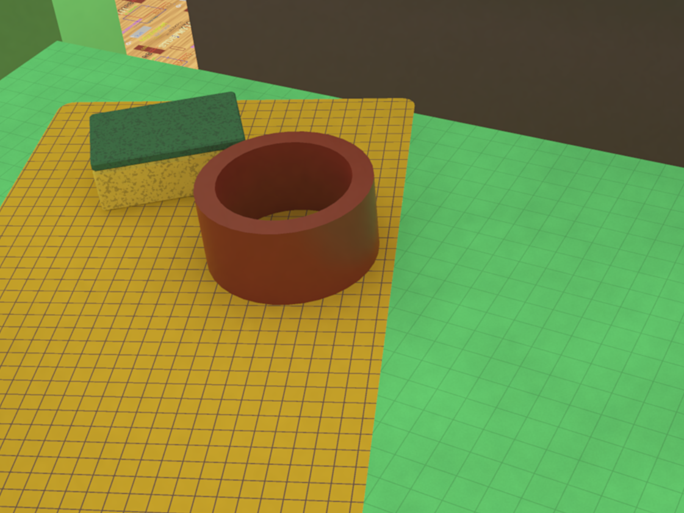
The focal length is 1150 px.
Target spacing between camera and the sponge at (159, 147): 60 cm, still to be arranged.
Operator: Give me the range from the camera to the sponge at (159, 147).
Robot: approximately 68.8 cm
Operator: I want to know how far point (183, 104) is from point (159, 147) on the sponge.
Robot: approximately 5.1 cm
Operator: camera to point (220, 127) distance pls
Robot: approximately 70.1 cm
